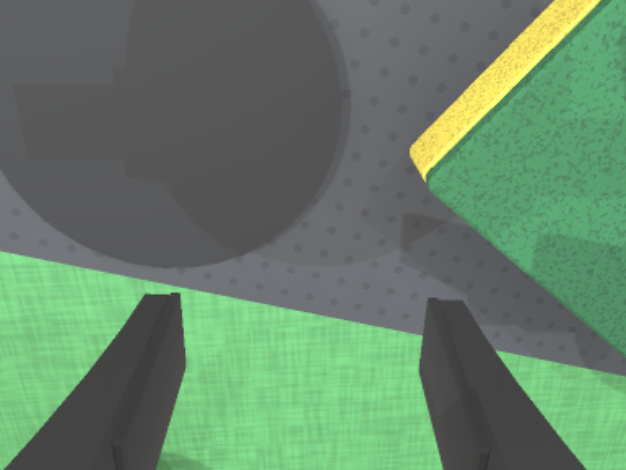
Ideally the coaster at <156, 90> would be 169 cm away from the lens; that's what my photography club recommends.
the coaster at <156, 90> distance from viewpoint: 15.7 cm
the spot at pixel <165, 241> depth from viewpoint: 18 cm
